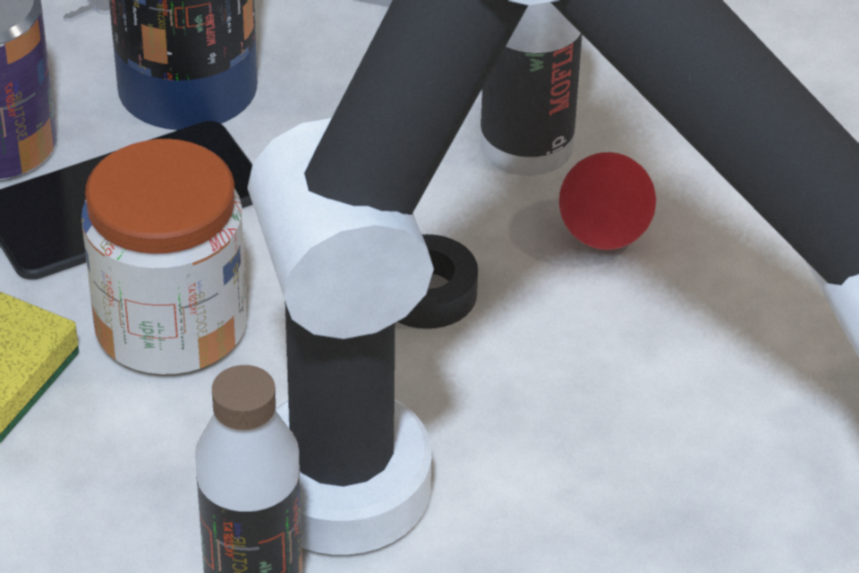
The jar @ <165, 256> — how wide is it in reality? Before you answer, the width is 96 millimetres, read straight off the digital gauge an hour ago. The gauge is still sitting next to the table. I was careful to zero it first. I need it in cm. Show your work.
Real size = 9.6 cm (your figure)
Answer: 9.6 cm
